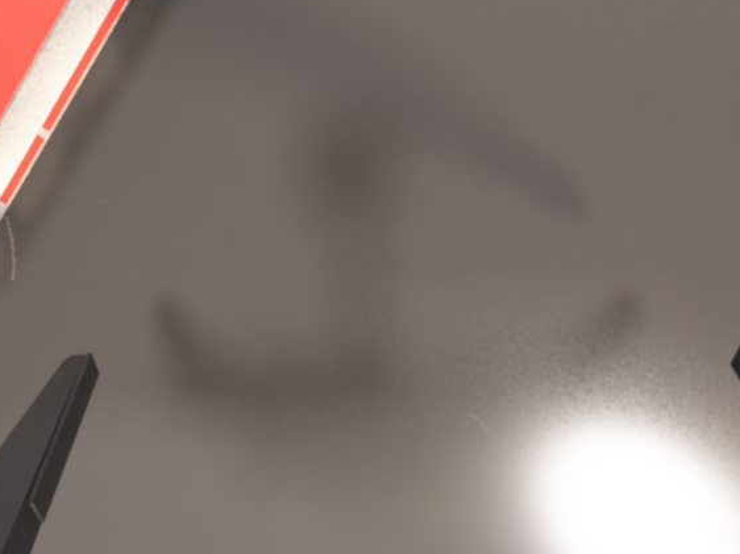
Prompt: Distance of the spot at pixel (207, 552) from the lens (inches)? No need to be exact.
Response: roughly 5 inches

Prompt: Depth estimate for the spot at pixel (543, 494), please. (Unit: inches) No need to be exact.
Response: roughly 5 inches

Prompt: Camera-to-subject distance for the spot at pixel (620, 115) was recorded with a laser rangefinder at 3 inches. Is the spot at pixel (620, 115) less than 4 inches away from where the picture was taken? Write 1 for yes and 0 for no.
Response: 1

